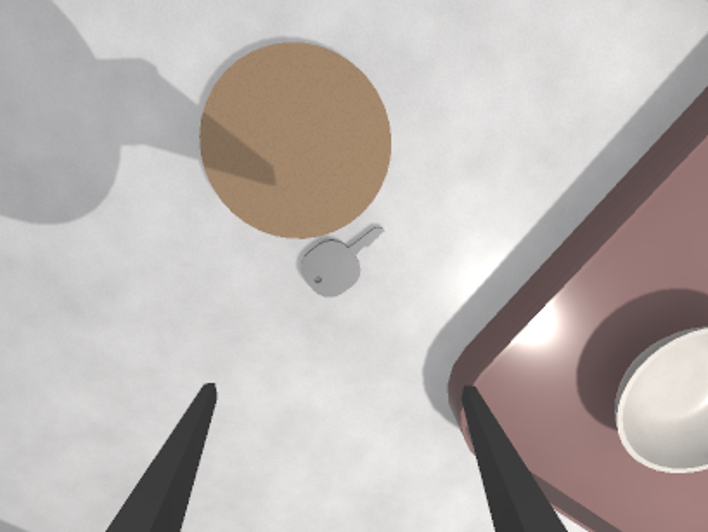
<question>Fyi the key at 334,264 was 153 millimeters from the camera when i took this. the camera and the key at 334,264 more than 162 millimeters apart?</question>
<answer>no</answer>
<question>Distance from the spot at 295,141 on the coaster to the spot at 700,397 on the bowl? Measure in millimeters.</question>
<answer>Taking depth into account, the spot at 700,397 on the bowl and the spot at 295,141 on the coaster are 202 millimeters apart.</answer>
